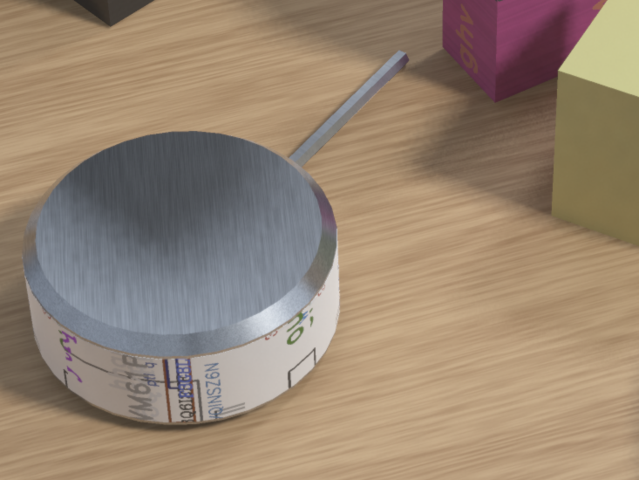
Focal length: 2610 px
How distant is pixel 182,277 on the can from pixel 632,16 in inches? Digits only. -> 5.8
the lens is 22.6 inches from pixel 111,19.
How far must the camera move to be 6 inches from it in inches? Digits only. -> 16.6
